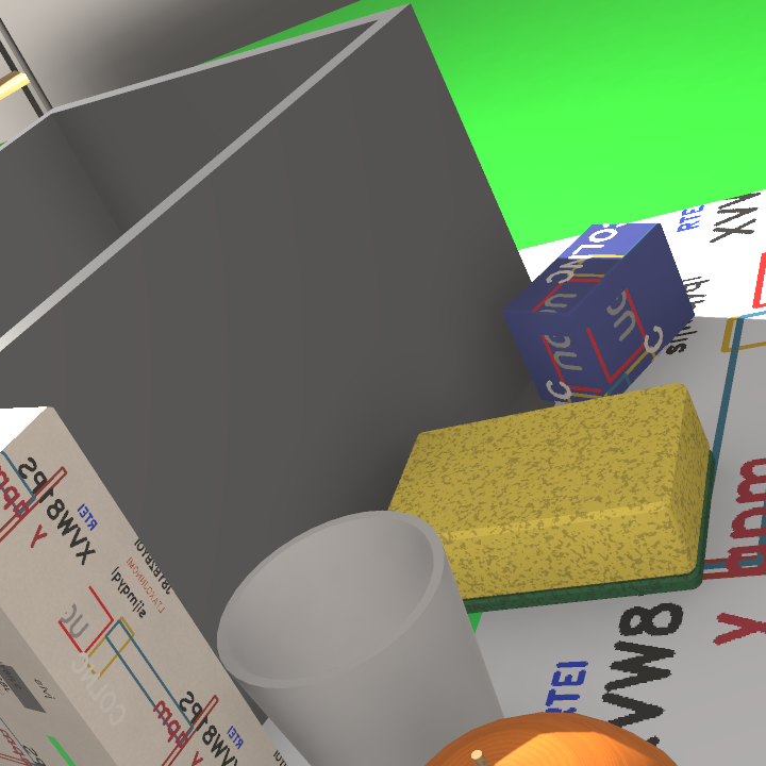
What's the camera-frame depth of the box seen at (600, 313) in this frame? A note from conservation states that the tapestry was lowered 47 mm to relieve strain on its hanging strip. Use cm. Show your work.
Actual span ≈ 7.8 cm
Edge pixels: (533, 379), (670, 248)
Span in the image = sqrt((670 - 533)^2 + (379 - 248)^2) = 190 px
Focal length ≈ 1250 px
Depth = focal length * actual span / span in the image = 1250 * 7.8 / 190 = 51.3 cm
